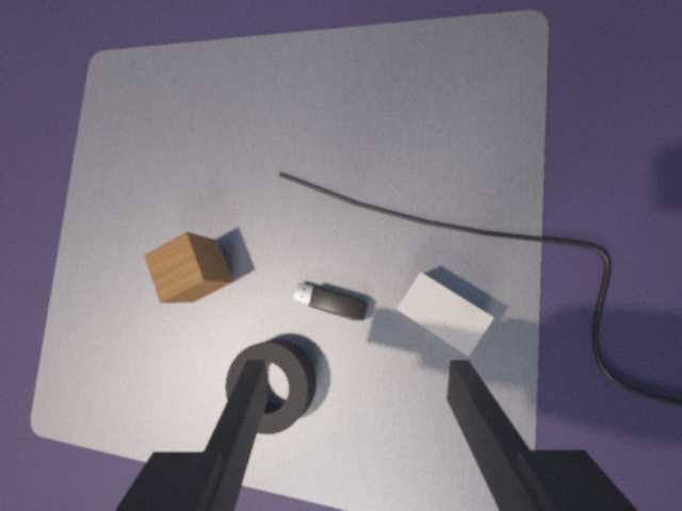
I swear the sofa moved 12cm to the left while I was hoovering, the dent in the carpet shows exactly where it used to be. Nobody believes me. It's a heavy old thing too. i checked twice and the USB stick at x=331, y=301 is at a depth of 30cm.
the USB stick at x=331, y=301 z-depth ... 30cm
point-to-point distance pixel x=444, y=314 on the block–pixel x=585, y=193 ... 15.2cm
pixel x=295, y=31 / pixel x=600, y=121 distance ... 29.4cm
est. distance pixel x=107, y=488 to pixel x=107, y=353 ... 13.1cm
